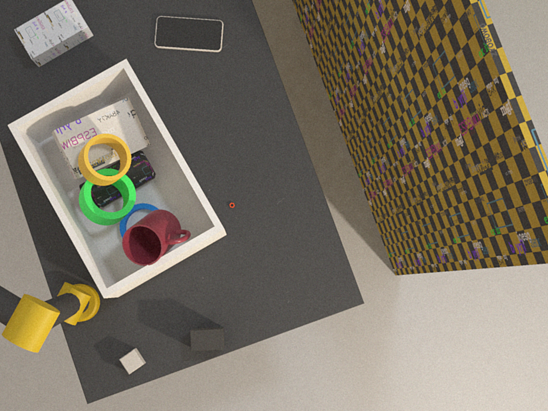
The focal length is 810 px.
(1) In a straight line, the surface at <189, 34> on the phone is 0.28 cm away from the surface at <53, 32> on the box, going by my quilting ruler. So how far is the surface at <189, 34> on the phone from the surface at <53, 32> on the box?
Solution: Roughly 0.28 metres. The 0.28 cm figure must have the wrong number or unit.
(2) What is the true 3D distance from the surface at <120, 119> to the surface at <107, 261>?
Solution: 0.3 metres
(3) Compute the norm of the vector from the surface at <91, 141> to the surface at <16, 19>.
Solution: 0.41 metres
